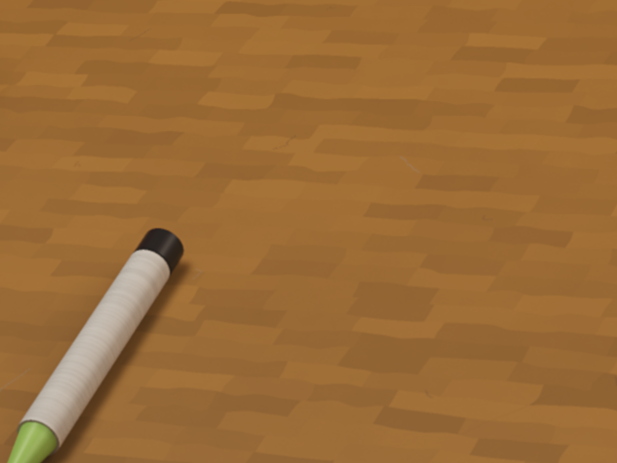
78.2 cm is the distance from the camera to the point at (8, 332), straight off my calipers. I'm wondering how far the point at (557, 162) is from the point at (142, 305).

11.3 cm

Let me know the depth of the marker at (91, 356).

74.7 cm

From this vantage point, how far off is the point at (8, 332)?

78.2 cm

